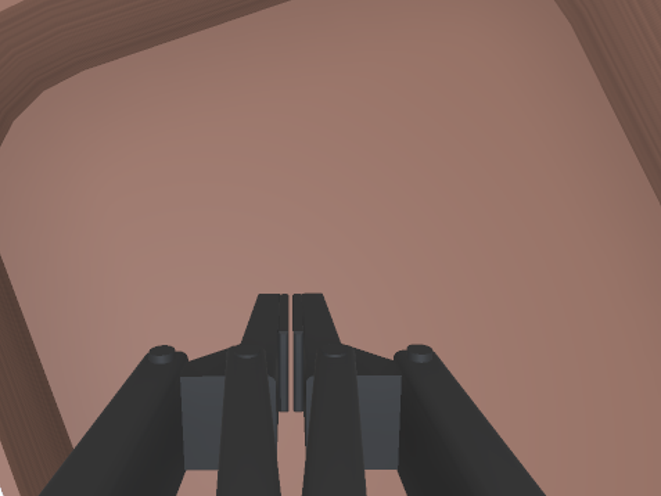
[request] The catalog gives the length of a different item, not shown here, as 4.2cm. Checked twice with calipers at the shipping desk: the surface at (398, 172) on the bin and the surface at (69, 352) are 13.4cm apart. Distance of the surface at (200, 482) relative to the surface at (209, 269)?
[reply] 7.2cm
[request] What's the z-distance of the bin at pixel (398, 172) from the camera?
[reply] It's 22.4cm away.
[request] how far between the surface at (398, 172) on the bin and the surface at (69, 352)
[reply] From what you told me, 13.4cm.
